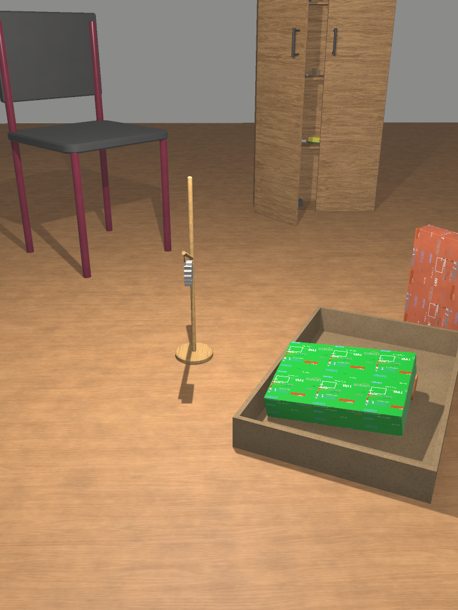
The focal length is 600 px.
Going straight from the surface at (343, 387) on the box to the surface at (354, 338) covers 41.6 cm.
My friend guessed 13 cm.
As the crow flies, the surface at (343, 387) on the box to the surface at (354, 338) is 41.6 cm.
